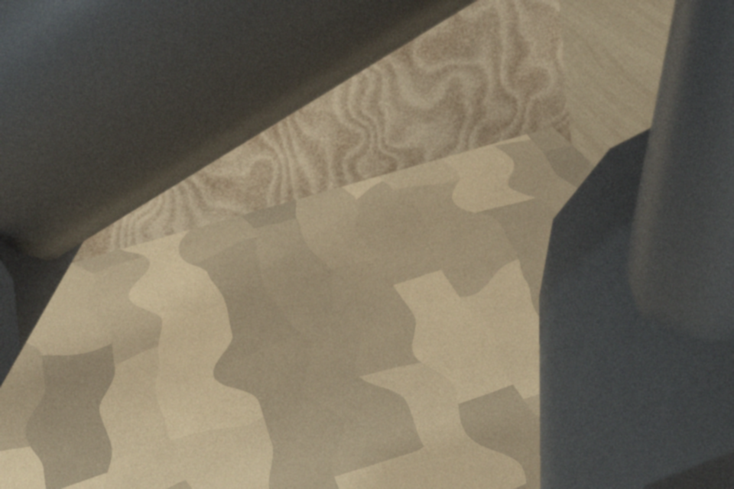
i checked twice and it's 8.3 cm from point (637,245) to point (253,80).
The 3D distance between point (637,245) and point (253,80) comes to 8.3 cm.
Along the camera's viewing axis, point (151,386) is 63.9 cm out.
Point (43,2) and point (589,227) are 12.5 cm apart.
